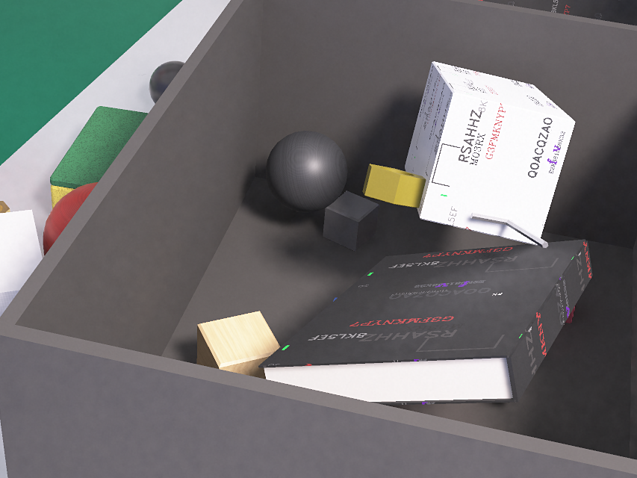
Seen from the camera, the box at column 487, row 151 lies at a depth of 63.3 cm.
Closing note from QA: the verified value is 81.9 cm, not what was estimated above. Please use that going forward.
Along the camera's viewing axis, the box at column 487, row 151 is 81.9 cm out.
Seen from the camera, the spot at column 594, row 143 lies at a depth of 102.2 cm.
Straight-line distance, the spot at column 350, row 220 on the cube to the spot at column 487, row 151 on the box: 23 cm.
